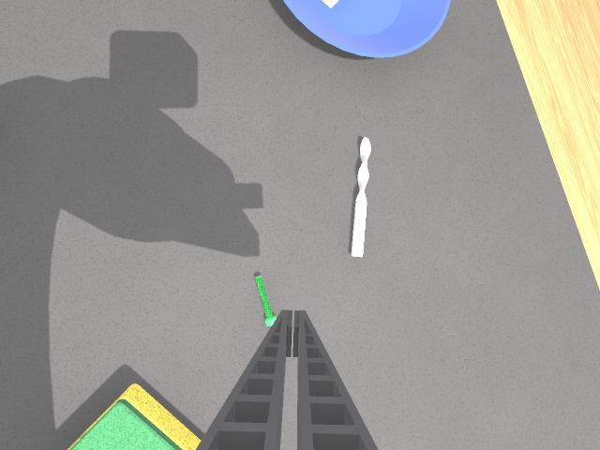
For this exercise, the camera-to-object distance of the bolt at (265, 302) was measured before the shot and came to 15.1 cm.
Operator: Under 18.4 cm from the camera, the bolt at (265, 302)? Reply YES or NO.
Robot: YES.
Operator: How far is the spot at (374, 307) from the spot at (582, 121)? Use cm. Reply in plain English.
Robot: The 3D distance between the spot at (374, 307) and the spot at (582, 121) comes to 138 cm.
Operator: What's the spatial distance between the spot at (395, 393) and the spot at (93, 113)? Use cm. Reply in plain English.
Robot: The Euclidean distance from the spot at (395, 393) to the spot at (93, 113) measures 23.1 cm.
